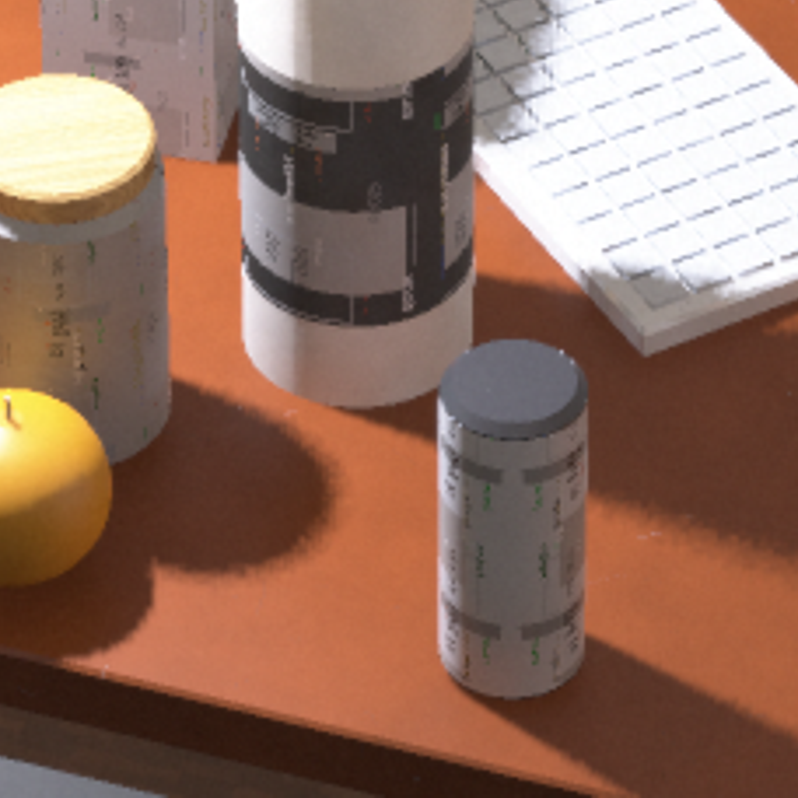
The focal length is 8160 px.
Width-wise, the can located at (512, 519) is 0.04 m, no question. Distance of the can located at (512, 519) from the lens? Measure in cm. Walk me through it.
Real span = 4.0 cm, as given
Opposite edges: (439, 519), (586, 519)
Apparent span = 586 − 439 = 147 px
Depth = focal length × real span / apparent span = 8160 × 4.0 / 147 = 222.0 cm
